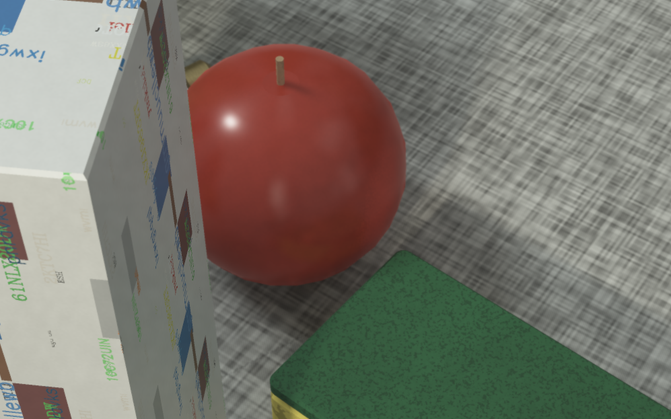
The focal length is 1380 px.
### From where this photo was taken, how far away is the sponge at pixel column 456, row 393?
Approximately 40.8 centimeters.

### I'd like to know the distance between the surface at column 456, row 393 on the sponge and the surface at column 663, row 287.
Somewhere around 10.6 centimeters.

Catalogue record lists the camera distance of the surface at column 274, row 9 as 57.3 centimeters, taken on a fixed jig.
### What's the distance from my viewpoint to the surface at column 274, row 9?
That's 57.3 centimeters.

